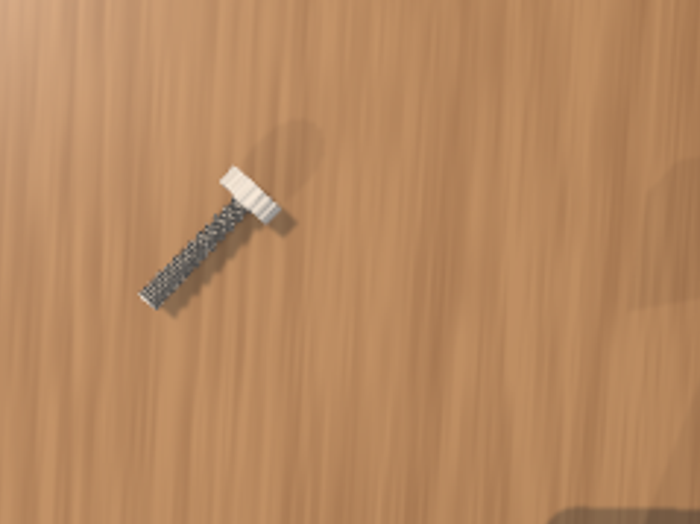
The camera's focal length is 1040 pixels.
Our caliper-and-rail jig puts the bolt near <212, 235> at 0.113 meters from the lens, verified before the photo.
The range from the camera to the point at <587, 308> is 0.121 meters.
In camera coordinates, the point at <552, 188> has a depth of 0.121 meters.
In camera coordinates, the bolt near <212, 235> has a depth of 0.113 meters.
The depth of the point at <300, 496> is 0.119 meters.
